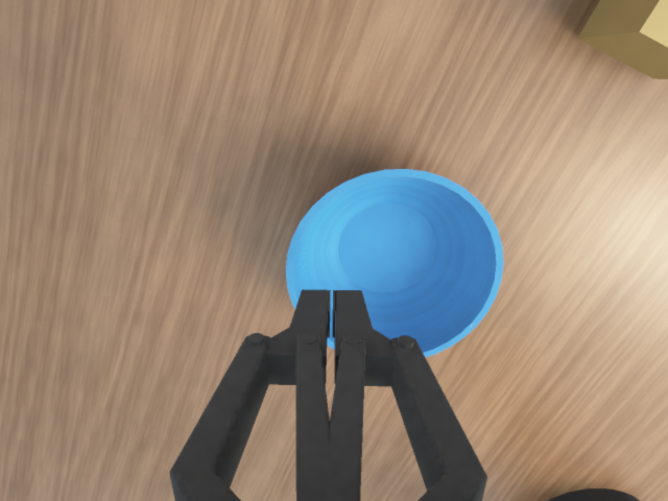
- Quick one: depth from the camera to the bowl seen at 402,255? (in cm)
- I'd estimate 20.5 cm.
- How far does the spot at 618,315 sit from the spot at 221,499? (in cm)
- Somewhere around 22.4 cm.
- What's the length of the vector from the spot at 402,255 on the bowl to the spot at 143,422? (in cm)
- Roughly 18.7 cm in a straight line.
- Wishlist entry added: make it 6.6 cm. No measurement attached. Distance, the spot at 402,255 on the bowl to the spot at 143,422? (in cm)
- About 18.7 cm.
